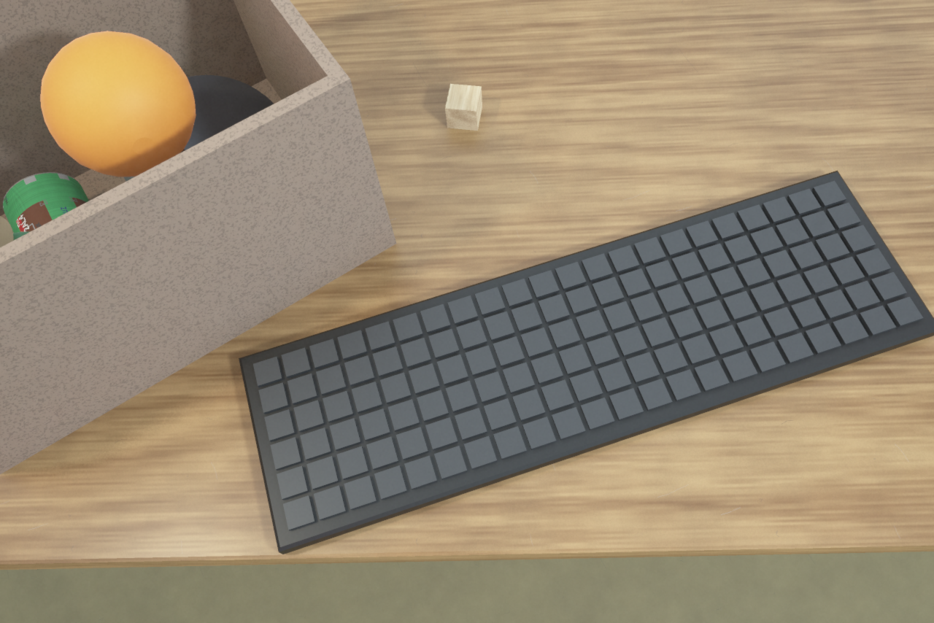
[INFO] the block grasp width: 3 centimeters
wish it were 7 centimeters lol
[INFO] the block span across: 3 centimeters
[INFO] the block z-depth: 57 centimeters
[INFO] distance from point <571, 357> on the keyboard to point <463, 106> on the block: 21 centimeters
